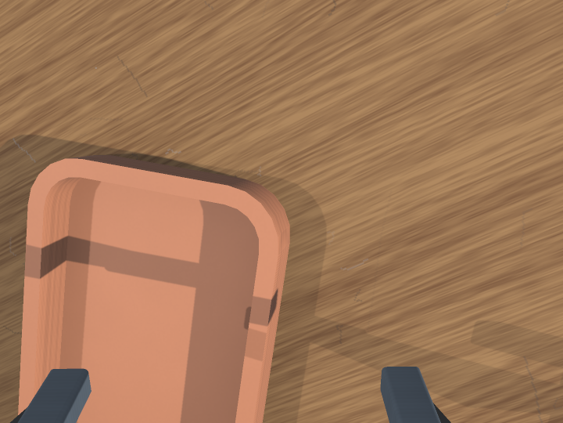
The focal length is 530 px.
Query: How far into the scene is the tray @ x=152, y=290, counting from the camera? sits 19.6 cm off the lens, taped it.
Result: 19.6 cm
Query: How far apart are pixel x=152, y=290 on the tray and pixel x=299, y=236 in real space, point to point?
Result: 5.9 cm
